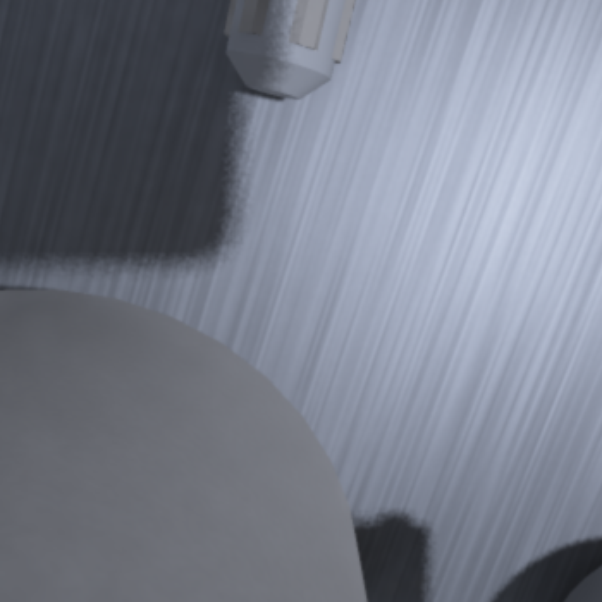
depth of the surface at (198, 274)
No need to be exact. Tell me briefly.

The depth is 9 centimetres.

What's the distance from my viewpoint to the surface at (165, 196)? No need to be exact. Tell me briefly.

Its depth is about 9 centimetres.

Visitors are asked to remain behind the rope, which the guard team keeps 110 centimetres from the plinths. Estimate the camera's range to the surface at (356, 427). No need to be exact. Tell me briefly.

About 10 centimetres from the camera.

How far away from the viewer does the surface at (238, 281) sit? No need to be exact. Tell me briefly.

The depth is 9 centimetres.

